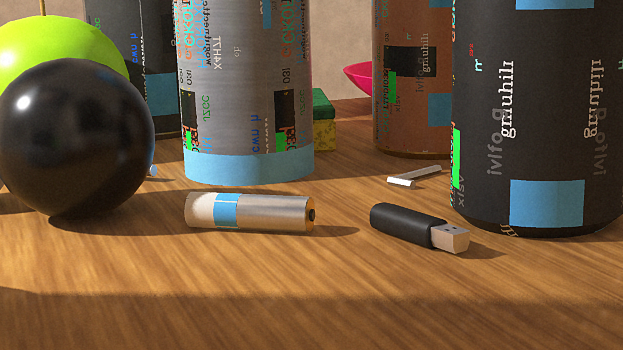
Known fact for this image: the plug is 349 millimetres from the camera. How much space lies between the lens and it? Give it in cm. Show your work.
Depth ≈ 34.9 cm (your figure)
Answer: 34.9 cm
